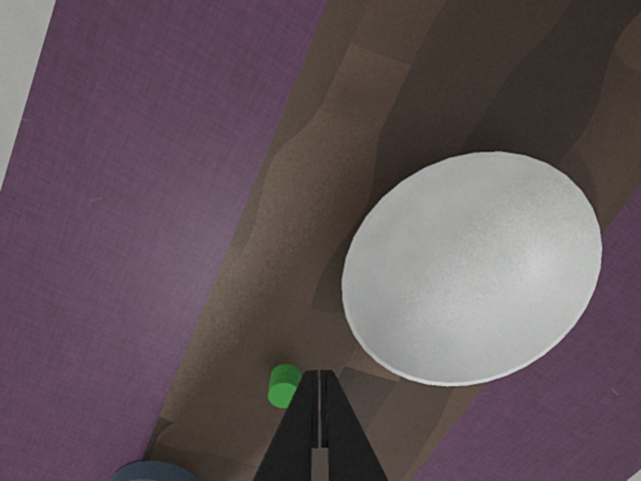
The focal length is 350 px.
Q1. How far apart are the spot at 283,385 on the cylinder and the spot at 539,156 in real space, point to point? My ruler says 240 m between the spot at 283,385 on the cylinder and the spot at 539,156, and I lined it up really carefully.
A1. I think there's been a mix-up: it looks like 240 mm, not 240 m.

